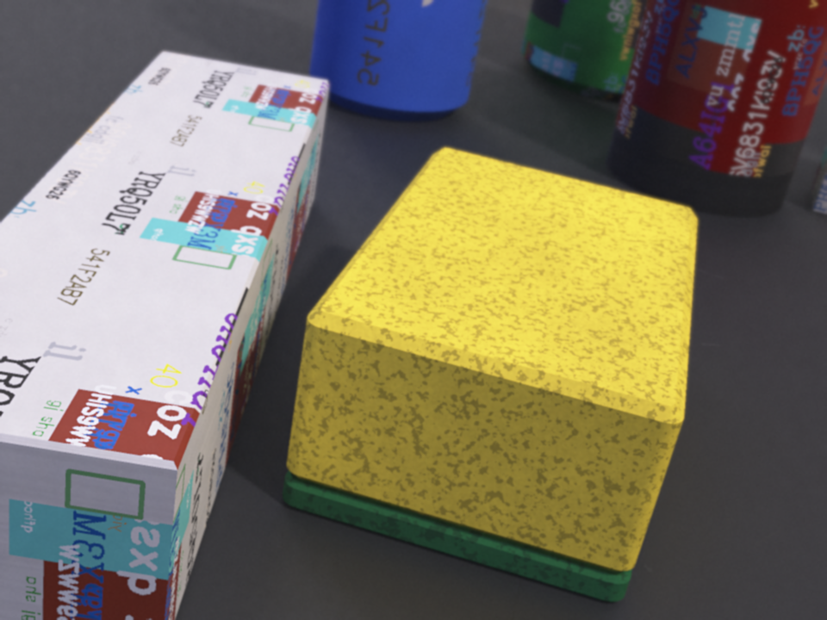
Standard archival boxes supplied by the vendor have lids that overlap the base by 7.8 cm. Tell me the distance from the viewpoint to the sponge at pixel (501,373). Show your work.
Actual span ≈ 6.2 cm
Edges: (316, 305), (683, 415)
Apparent span = √((683 - 316)² + (415 - 305)²) = 383 px
Focal length ≈ 1130 px
Distance = focal length · actual span / apparent span = 1130 · 6.2 / 383 = 18.3 cm
